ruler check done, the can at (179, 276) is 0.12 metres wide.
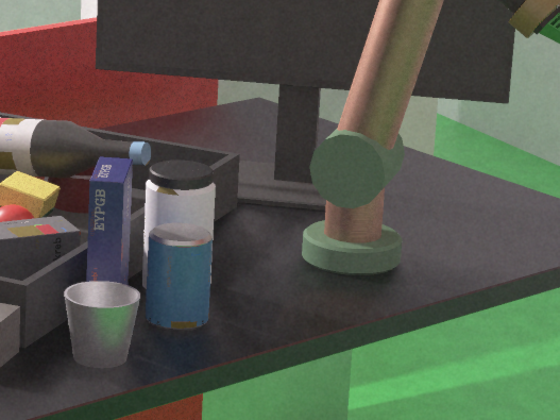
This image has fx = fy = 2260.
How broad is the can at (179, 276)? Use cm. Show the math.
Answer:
Physical size = 12.0 cm (from the question)
Answer: 12.0 cm
